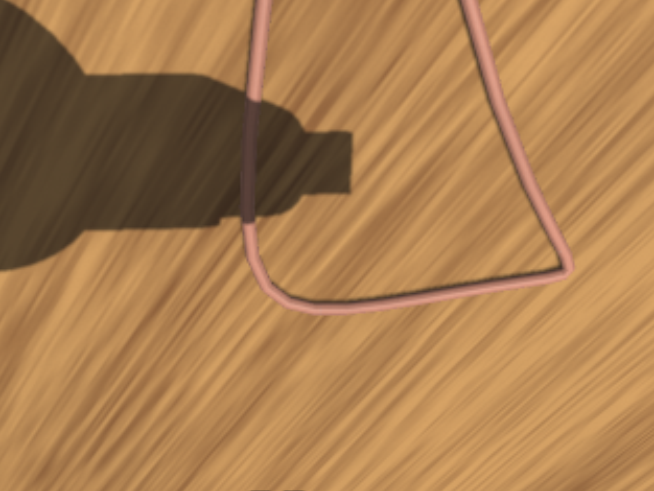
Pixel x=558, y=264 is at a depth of 7.7 inches.
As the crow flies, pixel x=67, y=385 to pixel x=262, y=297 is 2.6 inches.
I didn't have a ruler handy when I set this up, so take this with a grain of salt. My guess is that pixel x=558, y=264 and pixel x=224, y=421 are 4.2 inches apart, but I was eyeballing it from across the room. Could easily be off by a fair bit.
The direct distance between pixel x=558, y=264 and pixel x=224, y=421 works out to 4.5 inches.
